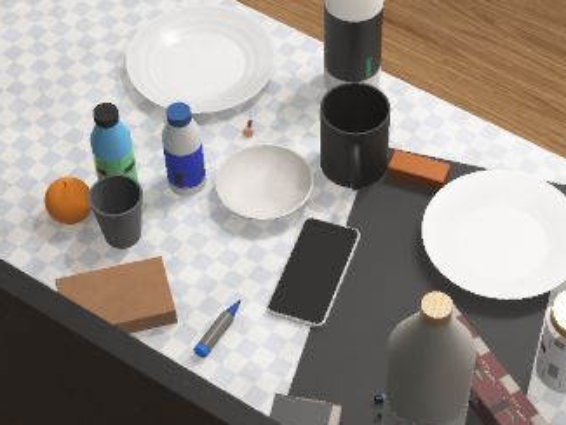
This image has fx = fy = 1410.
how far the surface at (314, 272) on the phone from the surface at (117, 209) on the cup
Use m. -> 0.26
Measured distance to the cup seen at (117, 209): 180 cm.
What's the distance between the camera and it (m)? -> 1.8
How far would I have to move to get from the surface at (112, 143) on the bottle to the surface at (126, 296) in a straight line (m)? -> 0.19
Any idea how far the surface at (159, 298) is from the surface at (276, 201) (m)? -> 0.22
